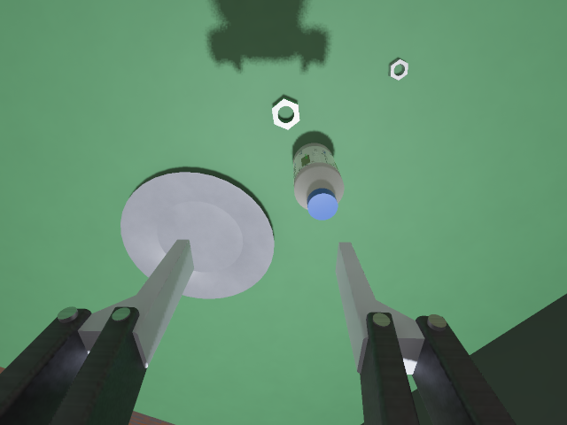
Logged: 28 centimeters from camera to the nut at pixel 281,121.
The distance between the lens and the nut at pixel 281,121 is 28 centimeters.
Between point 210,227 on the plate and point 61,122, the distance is 18.4 centimeters.
